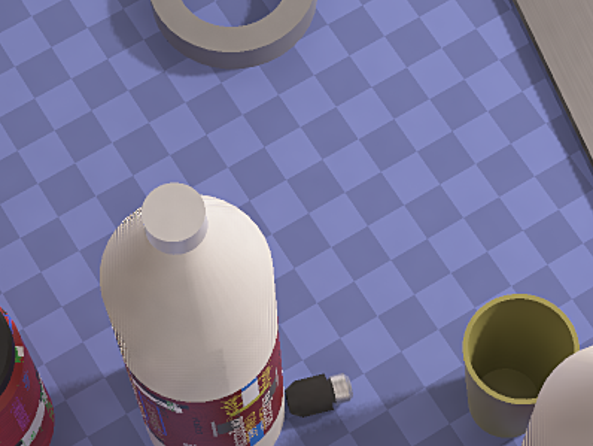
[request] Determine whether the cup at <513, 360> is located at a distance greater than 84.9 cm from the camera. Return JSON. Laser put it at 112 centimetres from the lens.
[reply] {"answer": true}
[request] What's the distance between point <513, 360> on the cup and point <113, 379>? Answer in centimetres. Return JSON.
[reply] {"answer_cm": 24.8}
